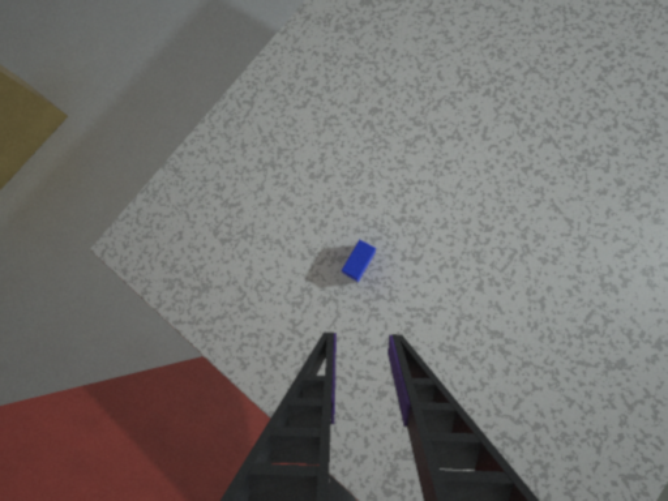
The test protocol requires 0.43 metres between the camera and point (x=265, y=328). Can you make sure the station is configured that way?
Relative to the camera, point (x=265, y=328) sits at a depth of 0.39 metres.
